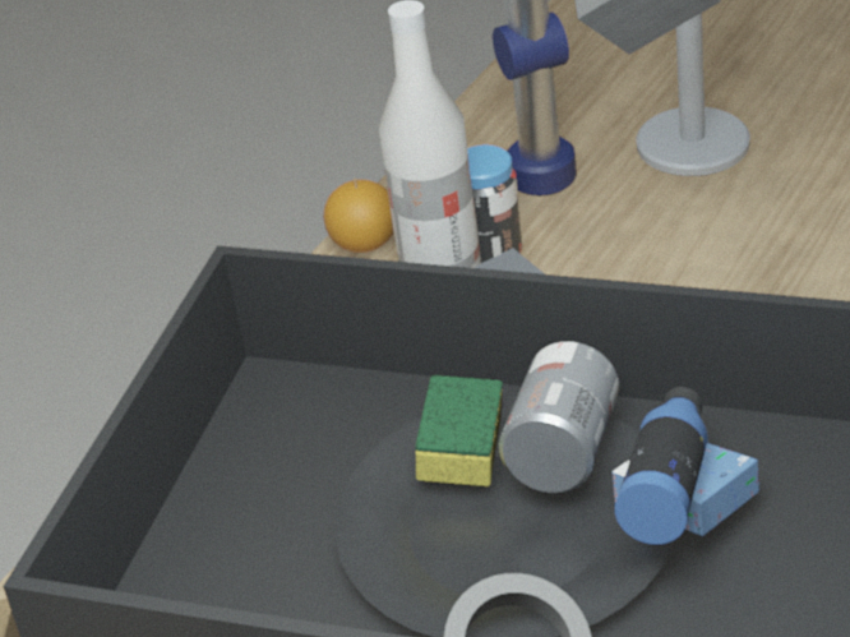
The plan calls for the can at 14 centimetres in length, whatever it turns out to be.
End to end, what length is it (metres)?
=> It measures roughly 0.12 m.
